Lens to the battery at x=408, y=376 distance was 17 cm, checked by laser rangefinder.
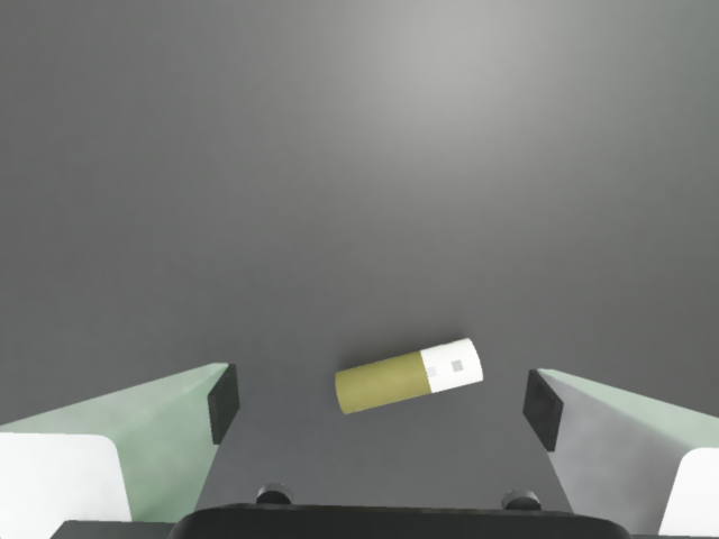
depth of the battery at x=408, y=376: 17 cm
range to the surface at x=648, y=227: 17.1 cm
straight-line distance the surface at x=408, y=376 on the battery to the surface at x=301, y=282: 7 cm
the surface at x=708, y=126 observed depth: 15.9 cm
